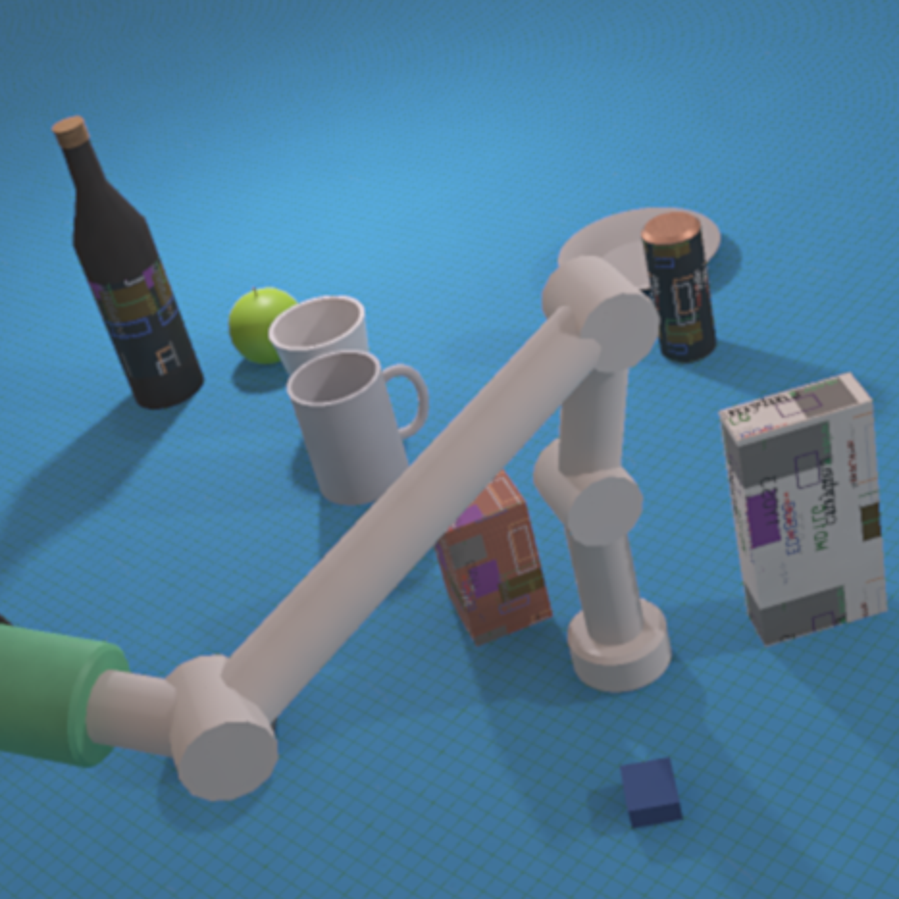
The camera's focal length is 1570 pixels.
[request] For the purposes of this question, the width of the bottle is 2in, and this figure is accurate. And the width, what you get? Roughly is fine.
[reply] 2in
